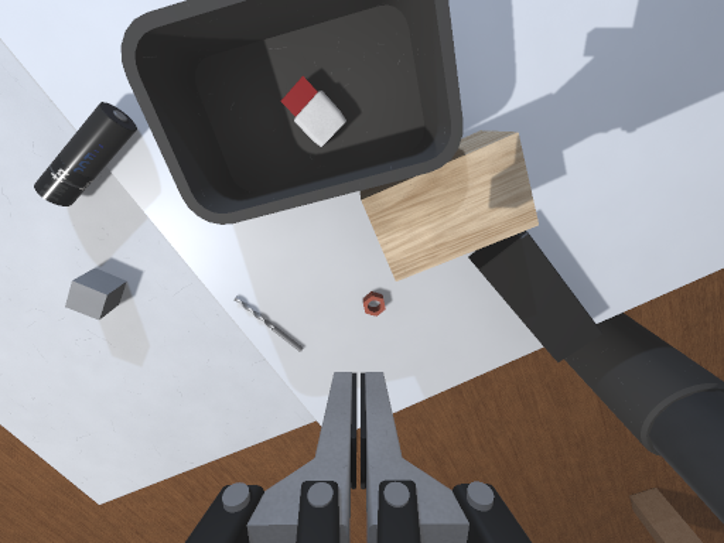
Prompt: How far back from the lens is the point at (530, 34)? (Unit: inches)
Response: The point at (530, 34) sits about 8.1 inches away.

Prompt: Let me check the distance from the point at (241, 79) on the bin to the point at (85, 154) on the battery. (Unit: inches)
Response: Straight line: 4 inches.

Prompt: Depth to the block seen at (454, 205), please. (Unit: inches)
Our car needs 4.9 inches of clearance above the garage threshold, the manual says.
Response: The block seen at (454, 205) sits about 7.4 inches away.

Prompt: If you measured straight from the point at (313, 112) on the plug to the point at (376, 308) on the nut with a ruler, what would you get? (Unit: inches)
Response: I'd say 5.7 inches.

